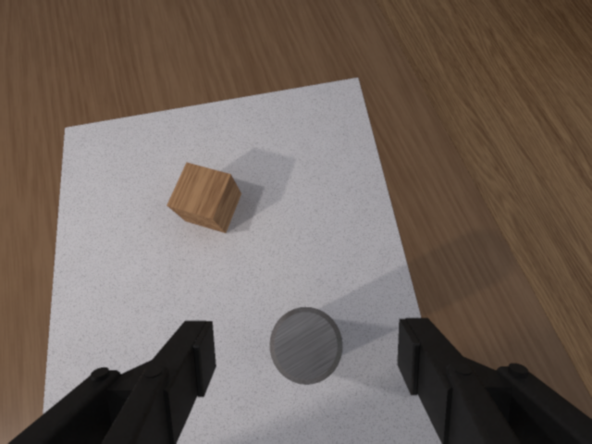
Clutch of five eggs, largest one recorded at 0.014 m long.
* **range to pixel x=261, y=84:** 0.481 m
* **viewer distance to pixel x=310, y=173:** 0.432 m
